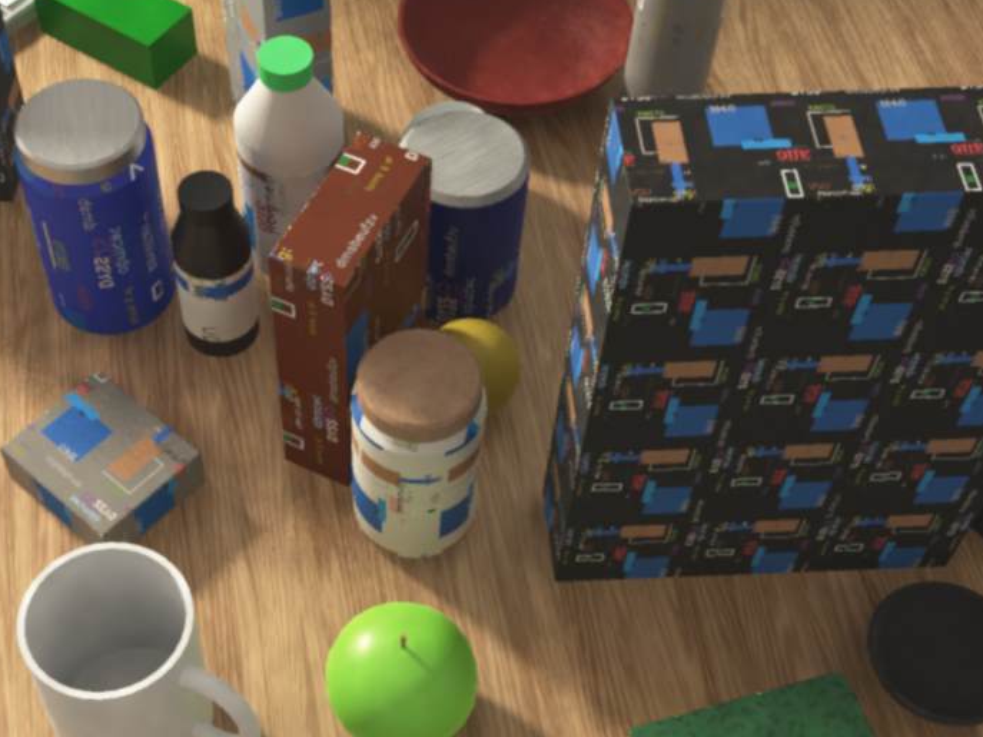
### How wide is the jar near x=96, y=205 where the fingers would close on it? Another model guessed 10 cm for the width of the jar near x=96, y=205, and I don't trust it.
Just about 7 cm.

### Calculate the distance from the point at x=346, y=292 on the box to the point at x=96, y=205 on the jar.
My estimate is 18 cm.

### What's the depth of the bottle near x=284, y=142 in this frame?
Depth: 84 cm.

